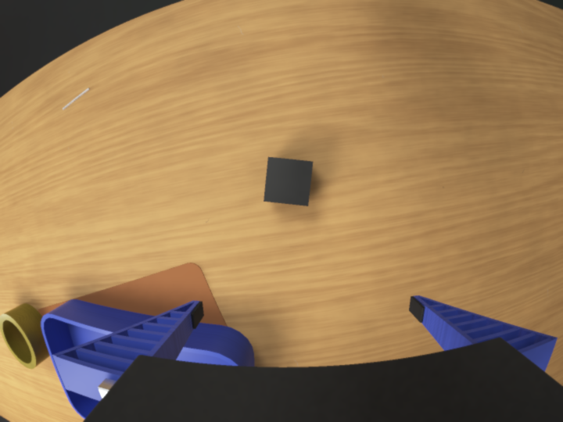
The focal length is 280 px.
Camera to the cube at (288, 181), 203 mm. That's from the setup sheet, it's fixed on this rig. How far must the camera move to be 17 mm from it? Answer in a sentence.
That comes to 186 mm.

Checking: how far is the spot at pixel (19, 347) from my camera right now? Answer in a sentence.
It's 254 mm away.

